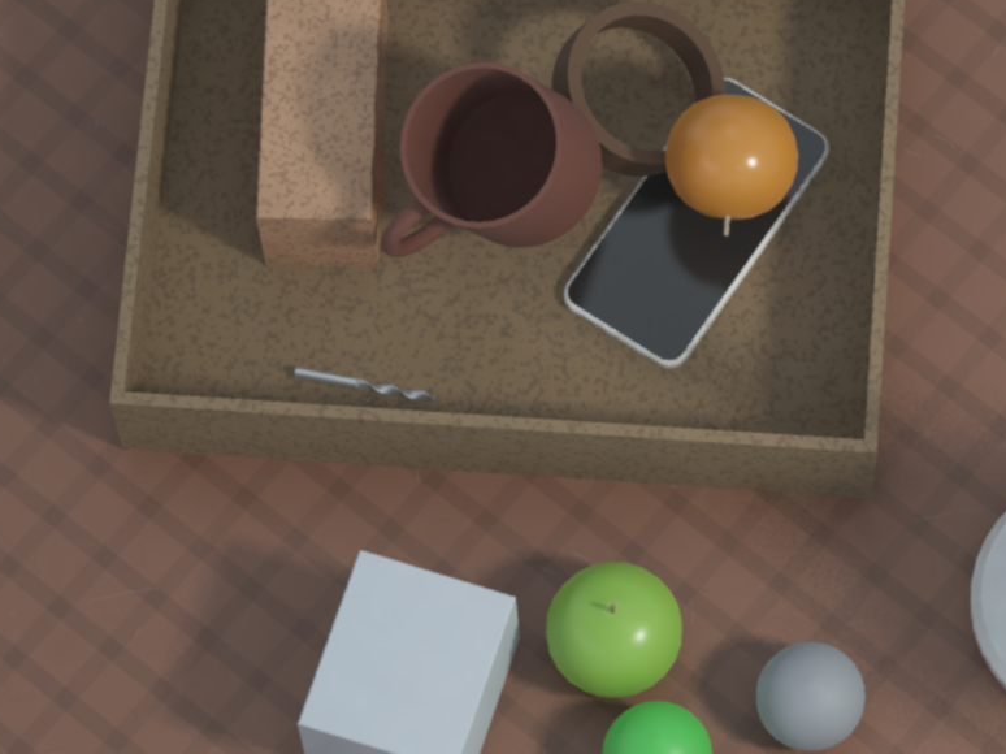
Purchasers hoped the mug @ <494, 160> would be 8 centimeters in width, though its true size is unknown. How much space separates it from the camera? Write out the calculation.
Real size: about 10.7 cm
Opposite edges: (402, 162), (599, 147)
Apparent size = sqrt((599 - 402)^2 + (162 - 147)^2) = 198 px
Focal length: about 5790 px
Distance from the camera = focal length * real size / apparent size = 5790 * 10.7 / 198 = 312.9 cm
